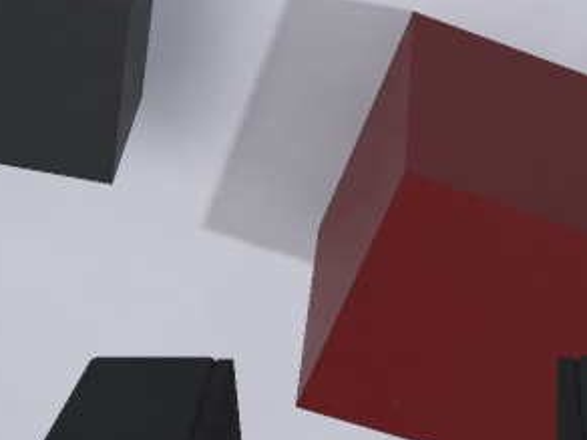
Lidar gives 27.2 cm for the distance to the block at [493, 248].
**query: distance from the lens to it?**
In camera coordinates, the block at [493, 248] has a depth of 27.2 cm.

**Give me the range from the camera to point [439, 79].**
Along the camera's viewing axis, point [439, 79] is 29.5 cm out.

